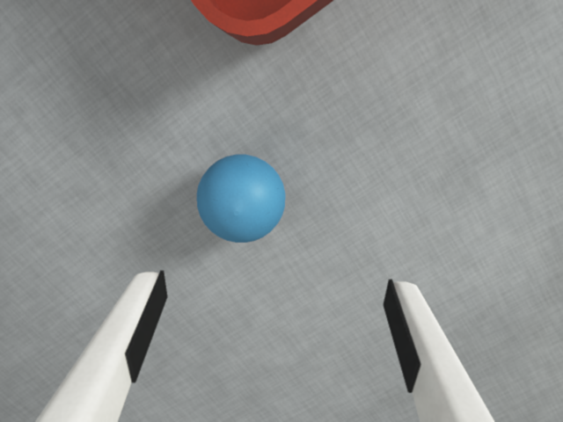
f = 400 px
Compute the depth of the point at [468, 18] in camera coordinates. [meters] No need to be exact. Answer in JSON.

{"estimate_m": 0.17}

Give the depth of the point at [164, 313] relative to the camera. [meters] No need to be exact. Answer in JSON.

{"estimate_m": 0.22}

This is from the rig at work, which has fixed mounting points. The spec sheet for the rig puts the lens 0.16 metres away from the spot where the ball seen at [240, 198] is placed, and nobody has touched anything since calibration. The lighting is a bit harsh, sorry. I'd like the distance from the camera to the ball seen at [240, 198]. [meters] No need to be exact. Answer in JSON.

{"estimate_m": 0.16}

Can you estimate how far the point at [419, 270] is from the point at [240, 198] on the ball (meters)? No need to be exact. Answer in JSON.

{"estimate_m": 0.11}

